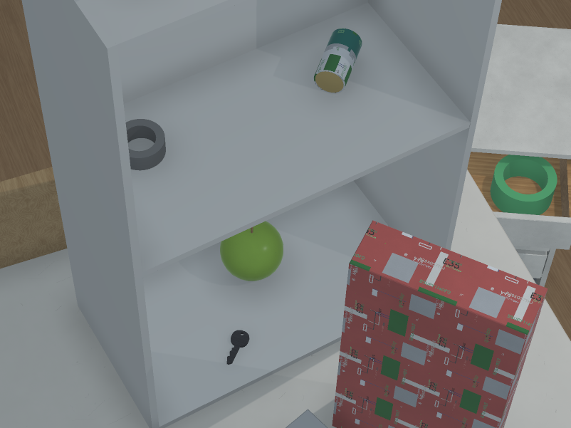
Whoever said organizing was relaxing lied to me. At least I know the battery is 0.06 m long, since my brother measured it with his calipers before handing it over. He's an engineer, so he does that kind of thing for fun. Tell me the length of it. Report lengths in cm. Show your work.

Actual size = 6.0 cm (from the question)
No estimate is needed, so the answer is 6.0 cm.
